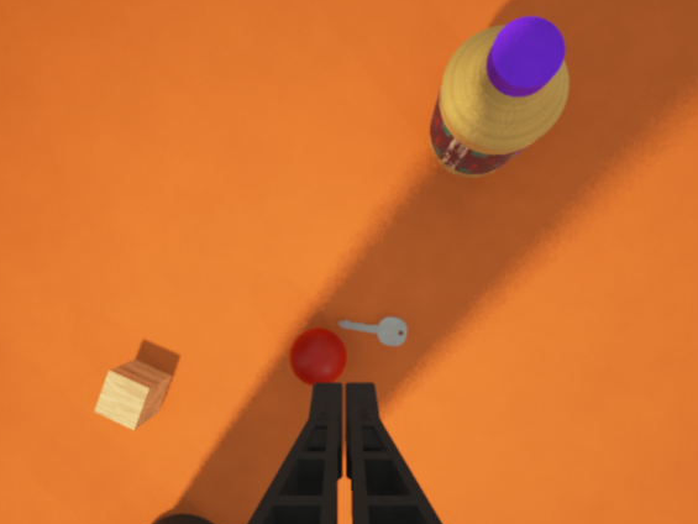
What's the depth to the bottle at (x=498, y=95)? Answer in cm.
21.8 cm
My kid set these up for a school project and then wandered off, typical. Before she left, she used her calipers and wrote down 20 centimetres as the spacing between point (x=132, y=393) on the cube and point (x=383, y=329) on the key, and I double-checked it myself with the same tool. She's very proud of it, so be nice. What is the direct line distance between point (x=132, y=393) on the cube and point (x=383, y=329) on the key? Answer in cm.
20 cm
